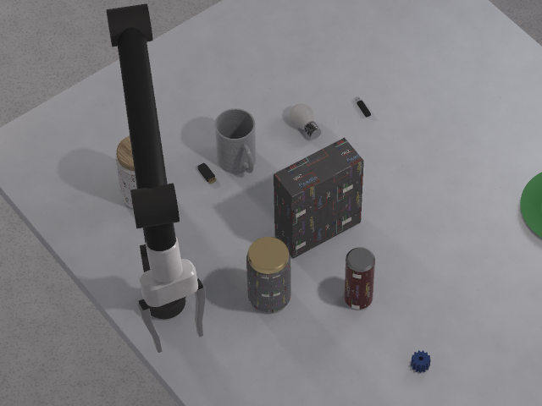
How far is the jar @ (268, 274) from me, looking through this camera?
approximately 3.06m

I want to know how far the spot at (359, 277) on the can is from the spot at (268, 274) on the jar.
approximately 0.16m

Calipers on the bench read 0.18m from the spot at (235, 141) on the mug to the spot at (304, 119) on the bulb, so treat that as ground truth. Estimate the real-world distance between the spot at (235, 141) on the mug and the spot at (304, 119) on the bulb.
0.18m

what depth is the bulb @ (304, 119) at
approximately 3.41m

